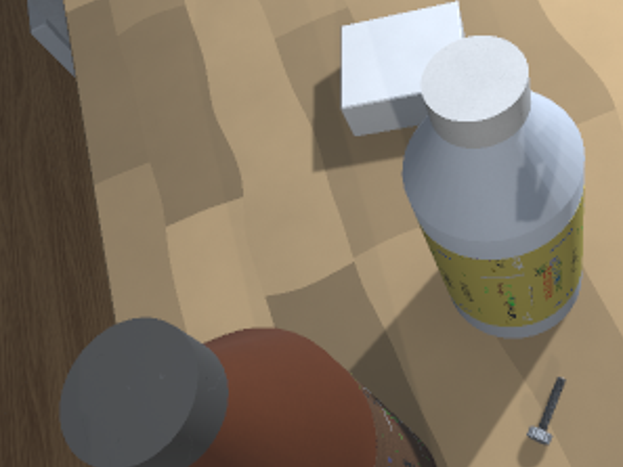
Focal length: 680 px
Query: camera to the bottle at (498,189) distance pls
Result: 19.9 centimeters
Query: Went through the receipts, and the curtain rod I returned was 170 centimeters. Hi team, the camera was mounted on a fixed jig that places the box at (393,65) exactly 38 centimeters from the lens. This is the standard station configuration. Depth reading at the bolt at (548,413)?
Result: 28.8 centimeters
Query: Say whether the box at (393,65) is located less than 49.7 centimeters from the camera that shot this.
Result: yes
